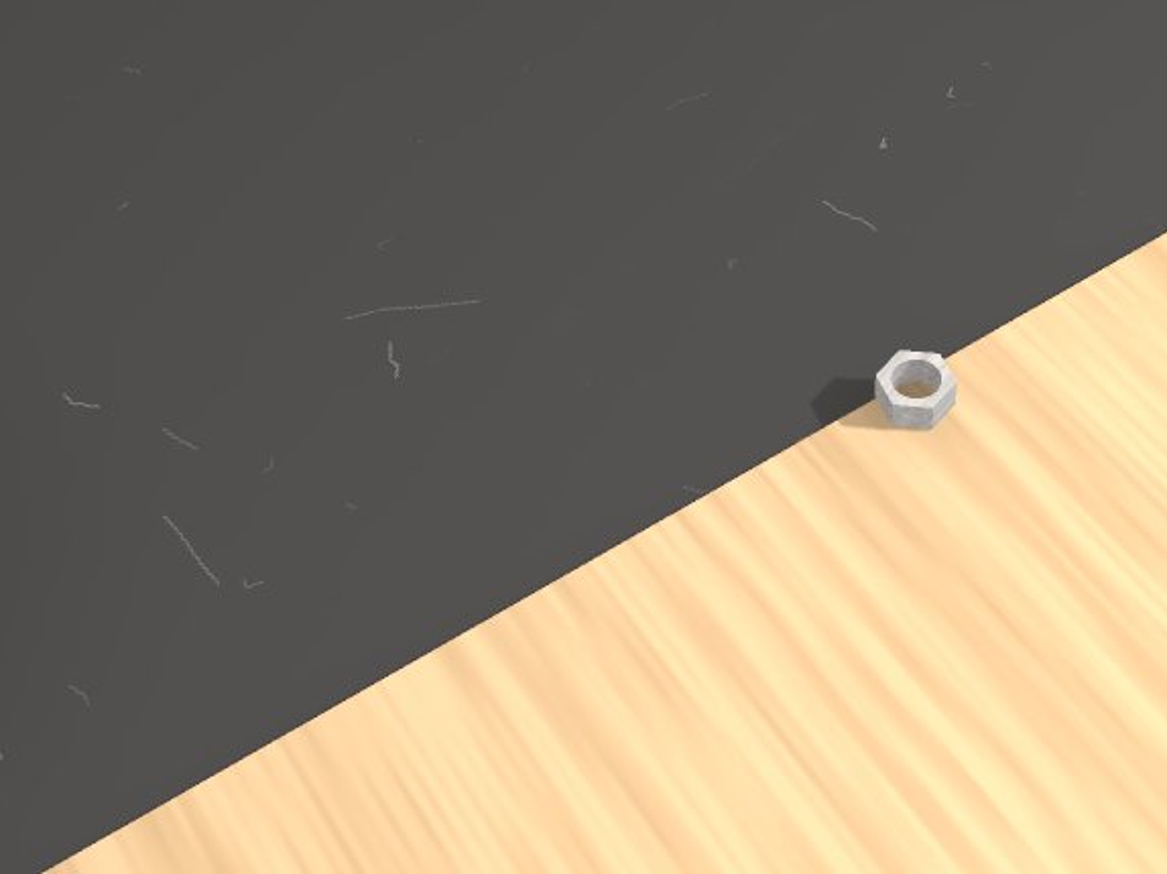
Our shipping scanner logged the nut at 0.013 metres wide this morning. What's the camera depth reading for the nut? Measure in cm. 34.8
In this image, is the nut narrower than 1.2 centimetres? no
